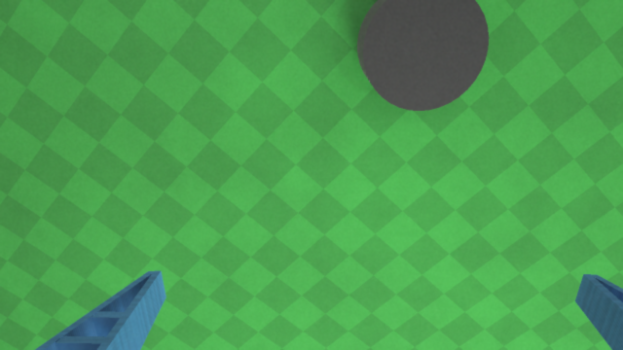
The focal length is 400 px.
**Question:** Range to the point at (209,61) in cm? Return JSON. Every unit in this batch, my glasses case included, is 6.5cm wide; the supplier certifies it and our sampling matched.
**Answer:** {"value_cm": 17}

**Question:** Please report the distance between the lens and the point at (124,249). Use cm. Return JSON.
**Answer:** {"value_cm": 21}

